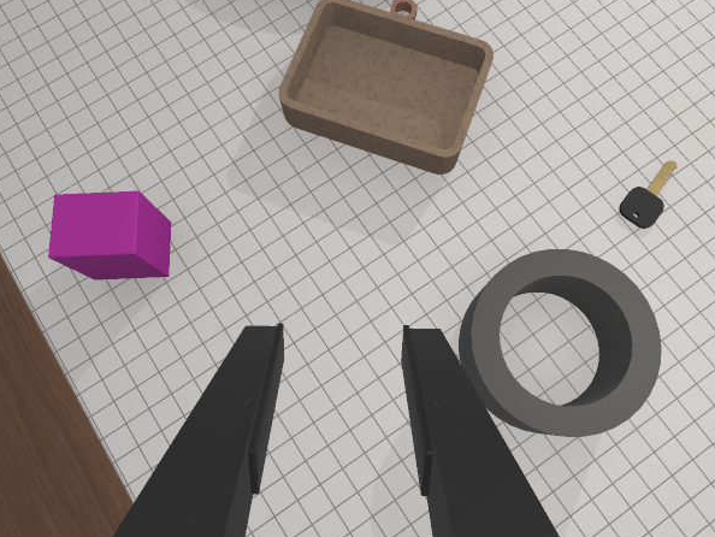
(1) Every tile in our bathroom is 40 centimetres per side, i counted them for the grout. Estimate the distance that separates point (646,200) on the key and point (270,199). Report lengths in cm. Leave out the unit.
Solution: 26.4
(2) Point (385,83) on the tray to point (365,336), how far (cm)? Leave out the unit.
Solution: 18.9
